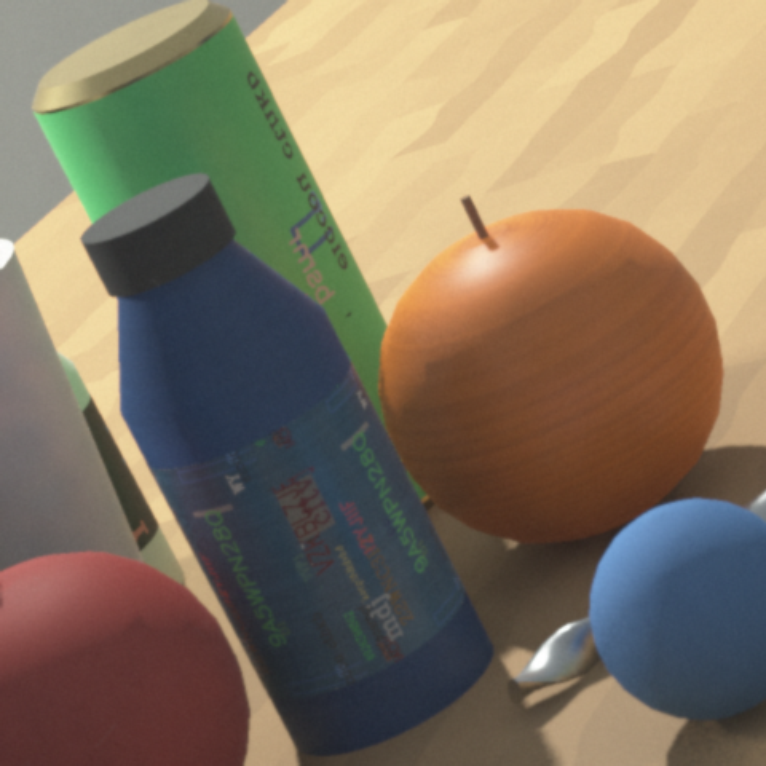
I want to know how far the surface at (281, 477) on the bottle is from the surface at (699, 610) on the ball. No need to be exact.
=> 11 centimetres
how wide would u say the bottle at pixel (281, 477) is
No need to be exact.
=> 5 centimetres
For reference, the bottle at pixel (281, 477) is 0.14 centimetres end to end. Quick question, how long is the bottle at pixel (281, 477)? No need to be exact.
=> 0.14 centimetres can't be right. It looks like about 13 centimetres.
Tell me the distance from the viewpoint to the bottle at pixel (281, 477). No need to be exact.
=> 78 centimetres
